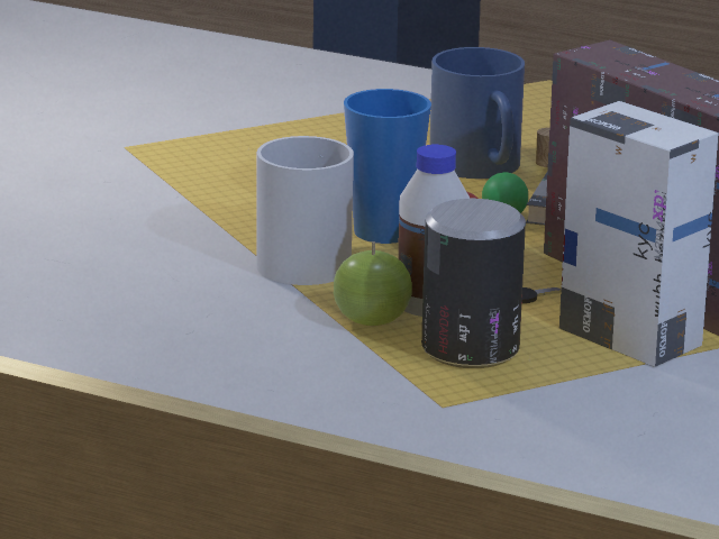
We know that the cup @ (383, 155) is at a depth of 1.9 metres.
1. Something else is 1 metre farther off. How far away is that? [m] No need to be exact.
2.9 metres
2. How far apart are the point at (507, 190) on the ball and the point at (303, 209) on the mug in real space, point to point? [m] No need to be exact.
roughly 0.2 metres
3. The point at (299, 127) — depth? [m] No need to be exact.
roughly 2.2 metres
